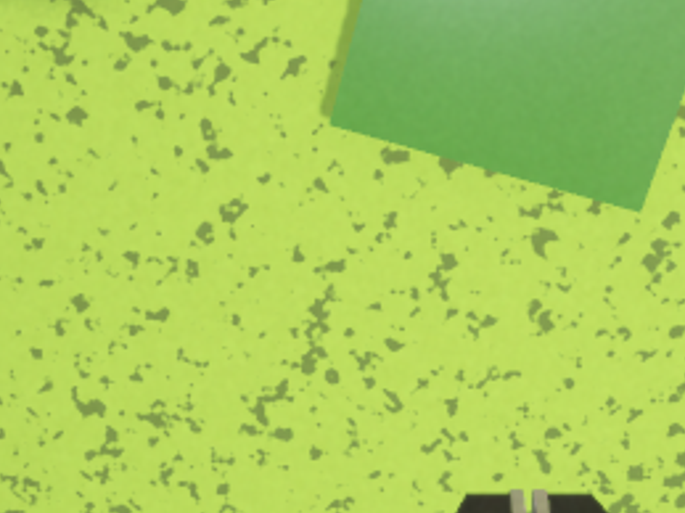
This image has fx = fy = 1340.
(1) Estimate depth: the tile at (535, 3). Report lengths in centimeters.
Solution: 21.4 centimeters
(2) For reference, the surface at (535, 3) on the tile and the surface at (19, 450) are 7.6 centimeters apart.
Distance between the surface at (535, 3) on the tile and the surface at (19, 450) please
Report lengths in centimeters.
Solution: 7.6 centimeters
